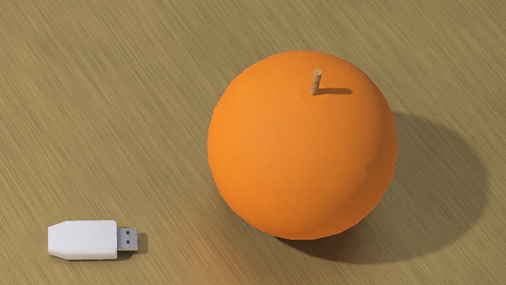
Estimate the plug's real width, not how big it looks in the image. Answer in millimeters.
Maybe 13 mm.

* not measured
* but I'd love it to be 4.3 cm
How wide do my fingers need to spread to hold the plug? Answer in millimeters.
roughly 13 mm

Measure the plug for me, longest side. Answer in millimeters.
30 mm.

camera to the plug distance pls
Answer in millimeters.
Approximately 460 mm.

